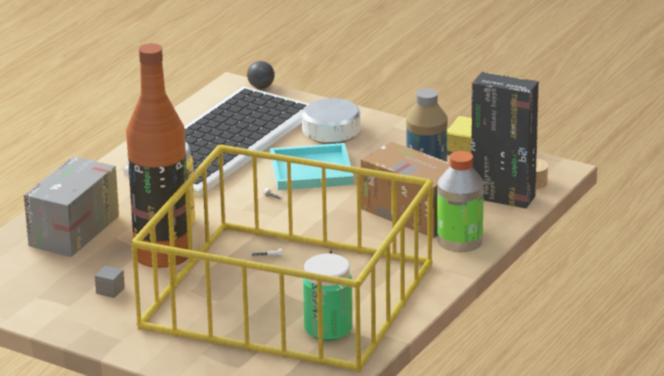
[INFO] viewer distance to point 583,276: 458 centimetres.
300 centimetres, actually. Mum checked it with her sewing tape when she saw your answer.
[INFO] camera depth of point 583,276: 300 centimetres.
